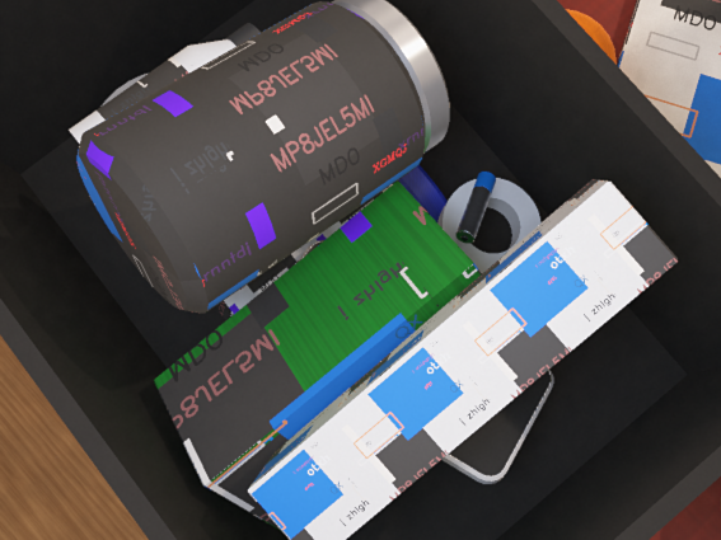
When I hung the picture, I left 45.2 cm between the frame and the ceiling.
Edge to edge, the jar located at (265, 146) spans 8.1 cm.
